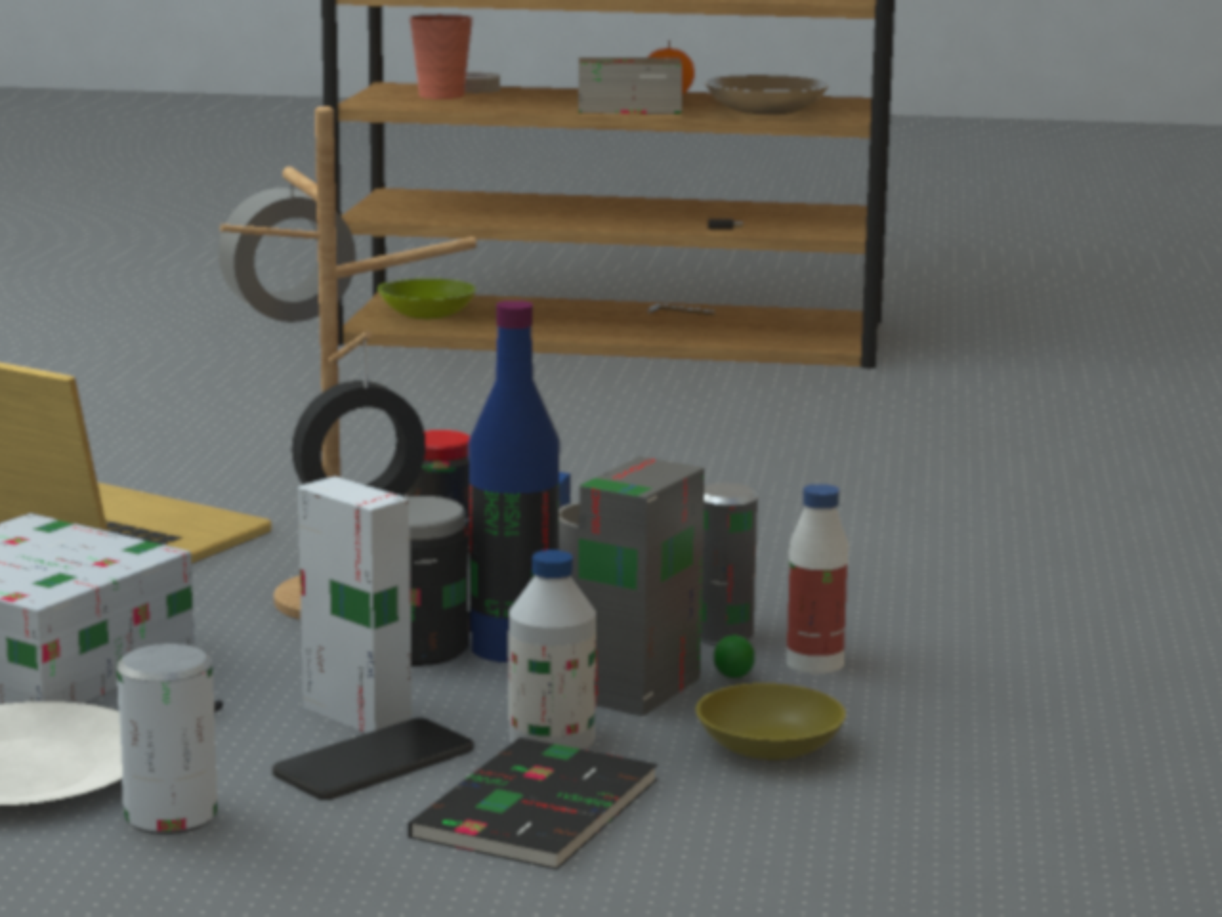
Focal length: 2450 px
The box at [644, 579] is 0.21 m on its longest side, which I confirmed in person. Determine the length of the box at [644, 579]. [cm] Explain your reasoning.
Actual size = 21.0 cm, as given
So the length is 21.0 cm.
